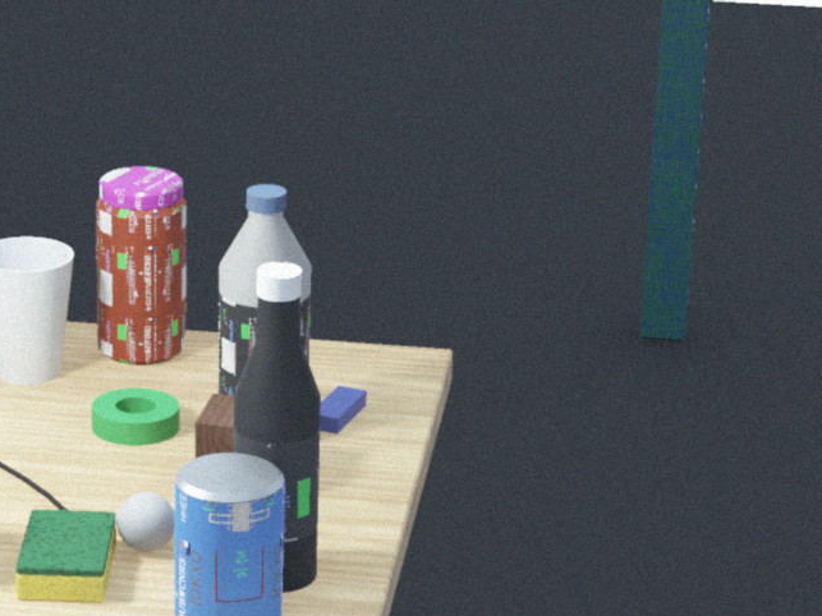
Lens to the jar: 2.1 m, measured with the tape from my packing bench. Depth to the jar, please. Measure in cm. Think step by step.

Distance ≈ 210.0 cm (as stated)
No estimate is needed, so the answer is 210.0 cm.
